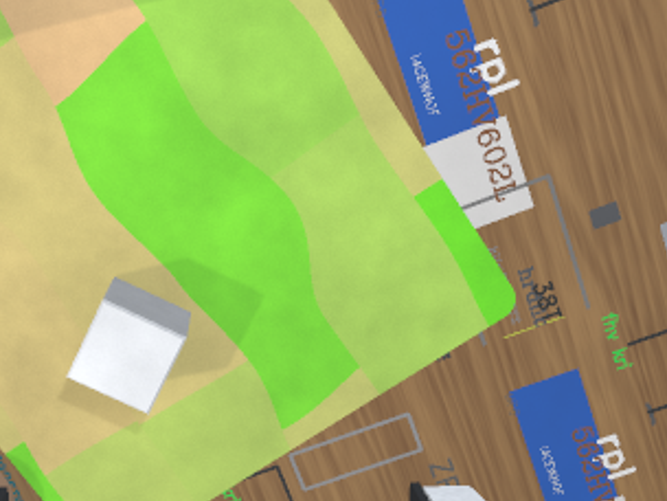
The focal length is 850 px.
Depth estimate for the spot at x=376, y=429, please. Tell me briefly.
Depth: 43.9 centimeters.
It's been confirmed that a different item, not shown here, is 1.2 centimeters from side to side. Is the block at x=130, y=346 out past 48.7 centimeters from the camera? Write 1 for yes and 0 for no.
0
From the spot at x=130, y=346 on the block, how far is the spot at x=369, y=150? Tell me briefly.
approx 14.3 centimeters
